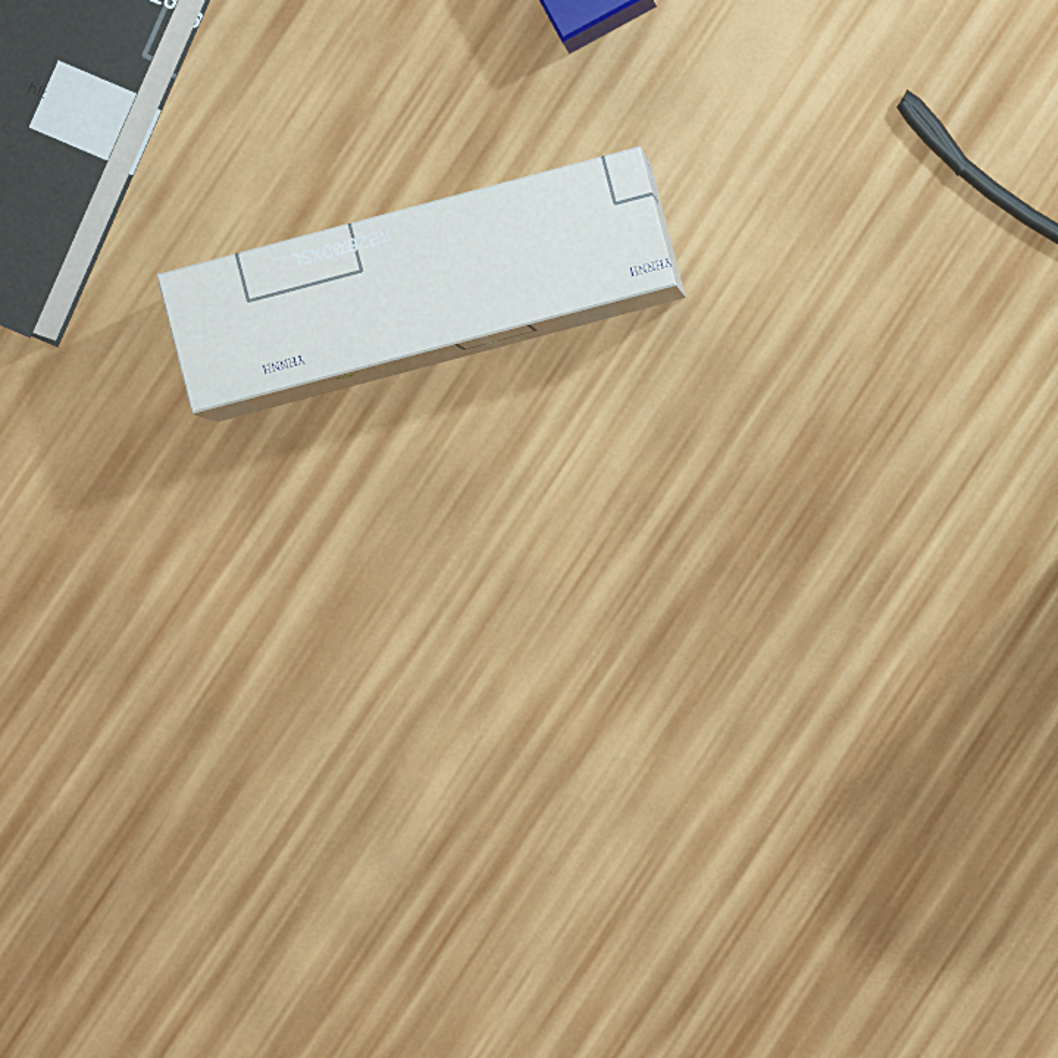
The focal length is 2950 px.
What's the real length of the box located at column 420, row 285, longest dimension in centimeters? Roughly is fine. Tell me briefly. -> The longest visible dimension of the box located at column 420, row 285 is 17 cm.
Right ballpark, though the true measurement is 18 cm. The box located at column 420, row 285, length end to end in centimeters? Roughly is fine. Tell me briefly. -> Along its longest axis, the box located at column 420, row 285 measures 18 cm.
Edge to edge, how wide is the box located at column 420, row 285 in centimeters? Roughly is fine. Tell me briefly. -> In reality, the box located at column 420, row 285 is 6 cm wide.
